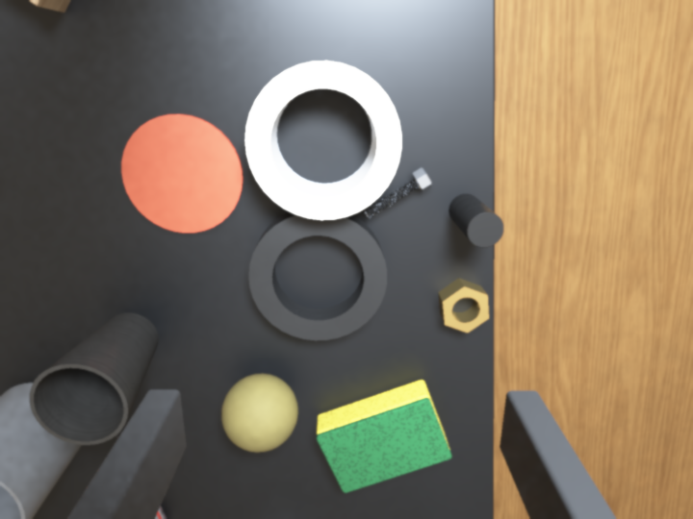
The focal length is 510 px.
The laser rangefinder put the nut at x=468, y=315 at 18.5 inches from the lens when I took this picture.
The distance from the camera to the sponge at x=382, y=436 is 19 inches.
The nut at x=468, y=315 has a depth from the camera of 18.5 inches.
